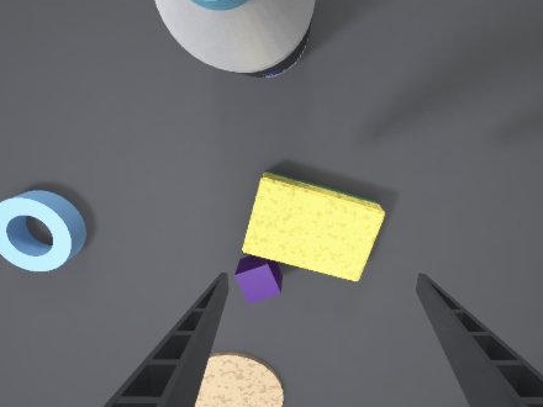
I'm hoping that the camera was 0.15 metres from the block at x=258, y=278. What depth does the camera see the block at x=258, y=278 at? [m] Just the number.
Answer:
0.255
